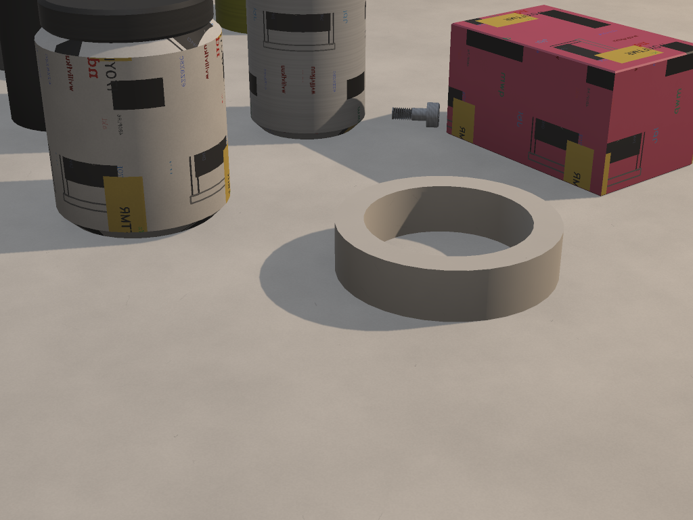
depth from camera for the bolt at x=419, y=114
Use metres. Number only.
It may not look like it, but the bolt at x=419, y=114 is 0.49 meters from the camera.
0.49
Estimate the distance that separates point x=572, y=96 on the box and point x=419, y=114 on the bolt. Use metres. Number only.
0.09
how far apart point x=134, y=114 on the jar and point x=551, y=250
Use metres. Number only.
0.146
